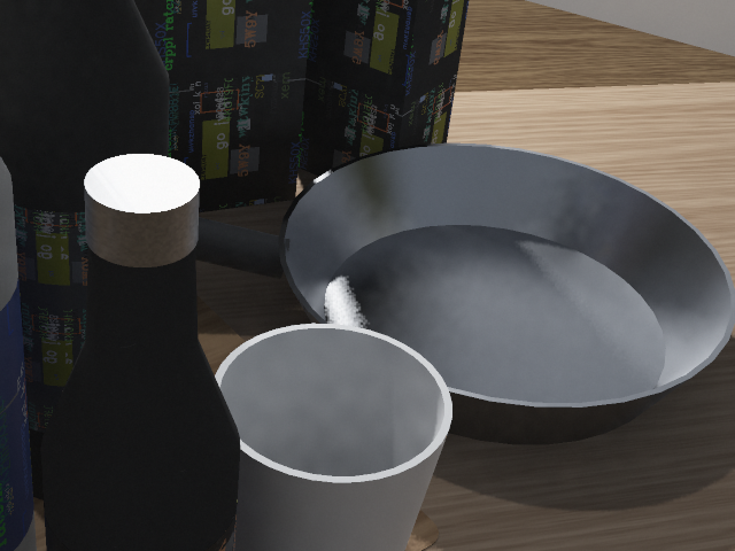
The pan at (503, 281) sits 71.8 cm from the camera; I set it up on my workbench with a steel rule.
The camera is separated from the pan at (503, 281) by 71.8 cm.
